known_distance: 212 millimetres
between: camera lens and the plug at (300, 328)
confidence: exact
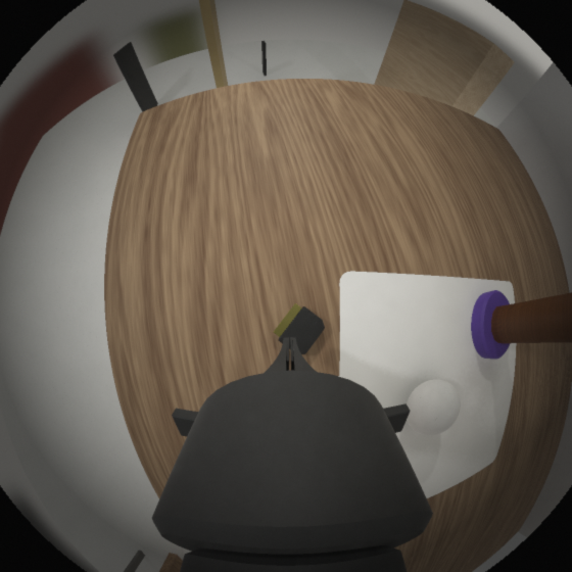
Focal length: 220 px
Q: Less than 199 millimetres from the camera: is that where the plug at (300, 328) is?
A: no
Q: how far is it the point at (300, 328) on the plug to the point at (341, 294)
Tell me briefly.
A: Straight line: 59 millimetres.
